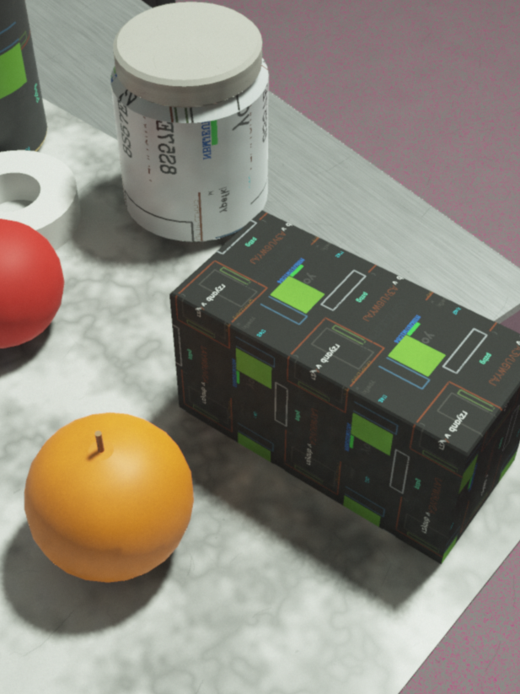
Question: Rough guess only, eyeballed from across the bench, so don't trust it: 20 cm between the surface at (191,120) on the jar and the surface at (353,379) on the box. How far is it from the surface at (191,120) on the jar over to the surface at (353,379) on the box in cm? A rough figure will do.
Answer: 16

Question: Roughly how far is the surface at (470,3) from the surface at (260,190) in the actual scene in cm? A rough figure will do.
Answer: 167

